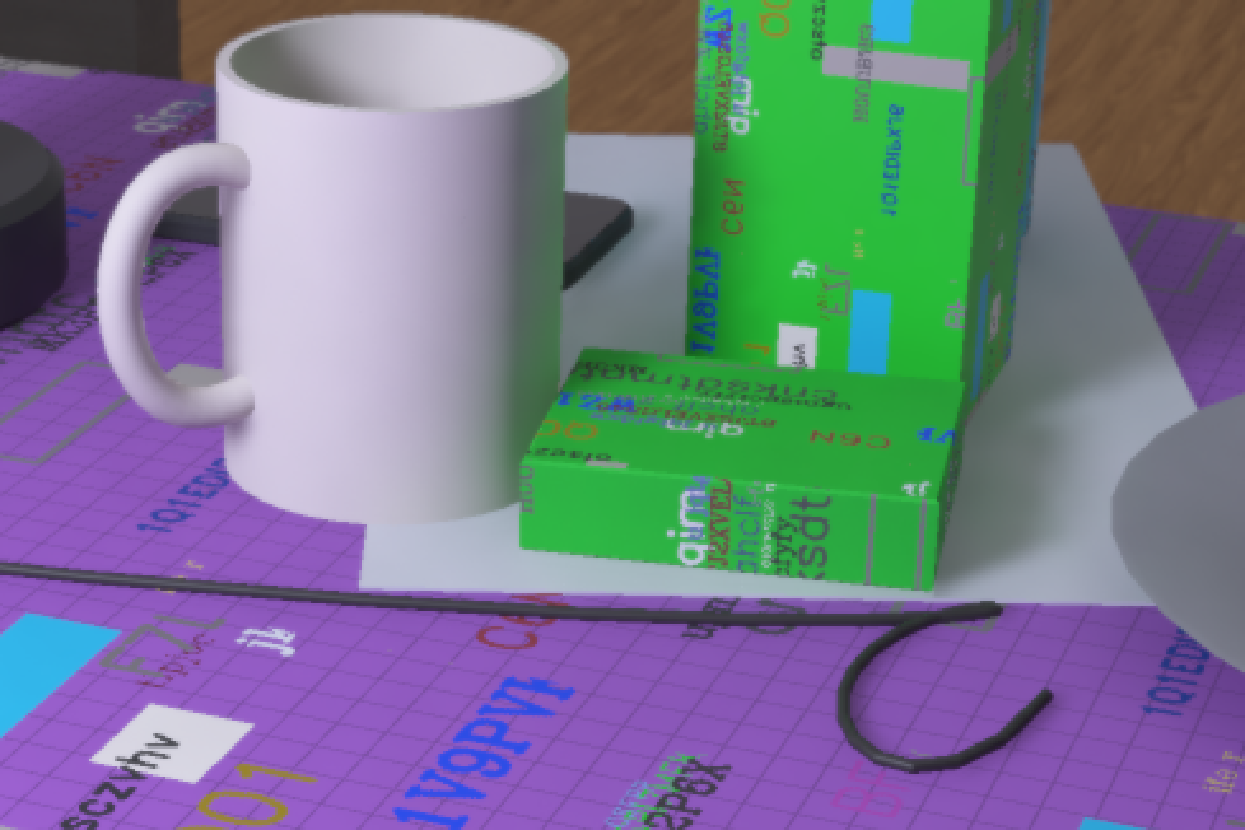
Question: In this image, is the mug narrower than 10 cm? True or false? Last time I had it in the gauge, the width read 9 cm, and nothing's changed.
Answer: true

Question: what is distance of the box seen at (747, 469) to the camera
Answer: 62.3 cm

